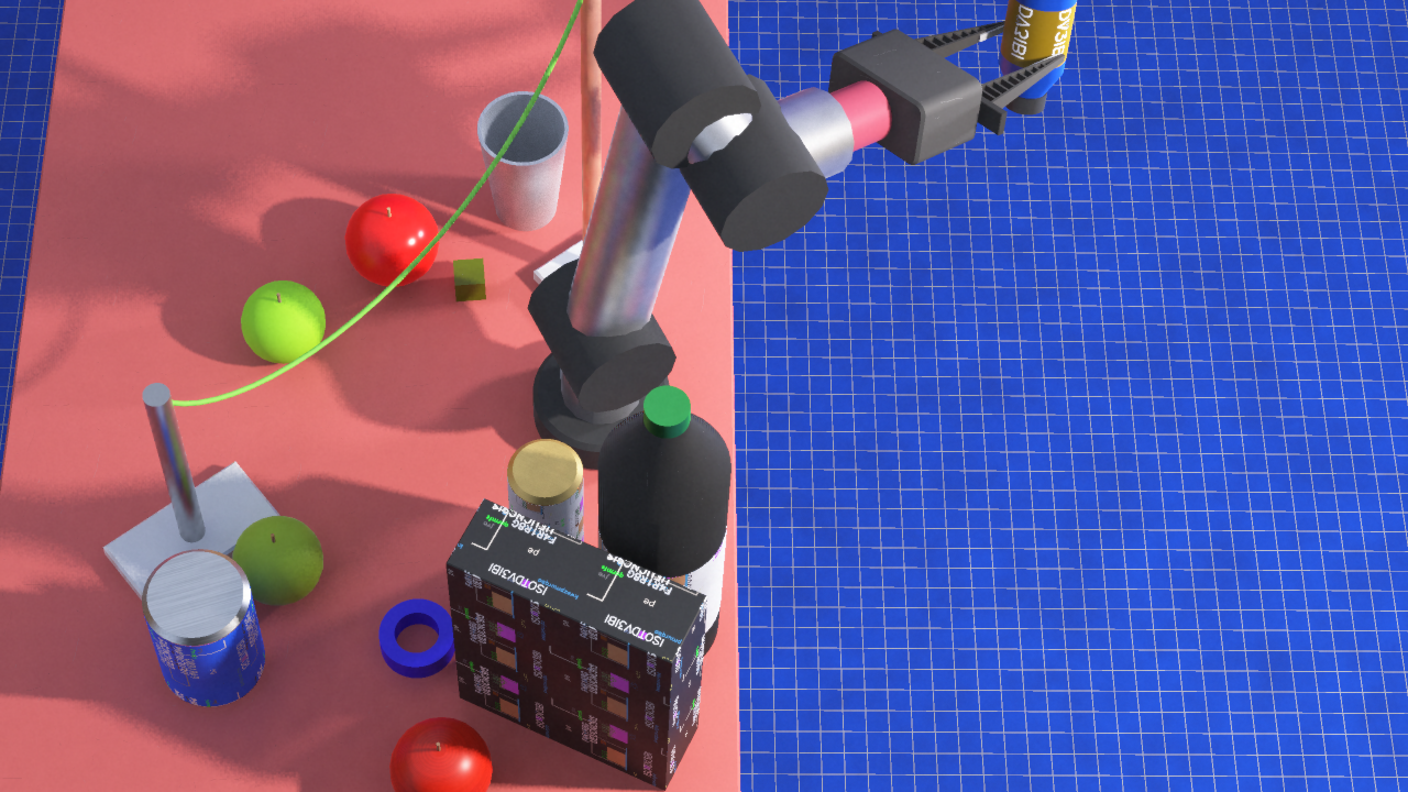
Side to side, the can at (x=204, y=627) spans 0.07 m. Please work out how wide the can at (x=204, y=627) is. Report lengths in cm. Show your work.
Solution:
Physical span = 7.0 cm (from the question)
Answer: 7.0 cm
